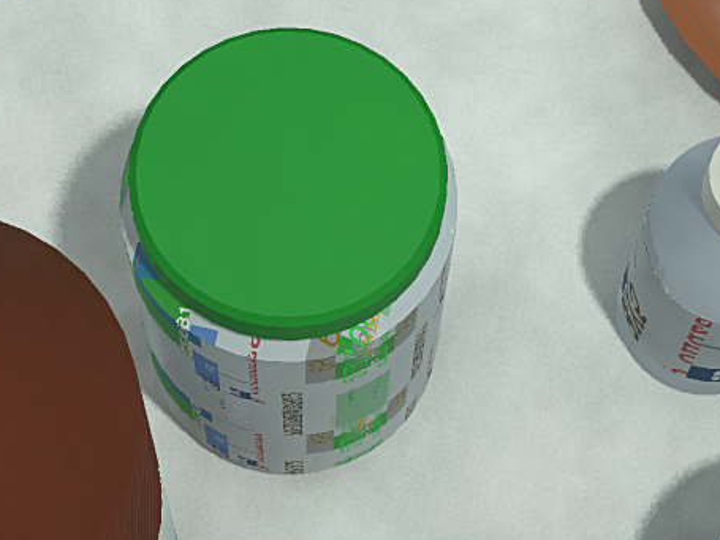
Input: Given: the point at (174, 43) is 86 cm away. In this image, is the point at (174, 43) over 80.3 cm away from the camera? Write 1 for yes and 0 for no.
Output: 1
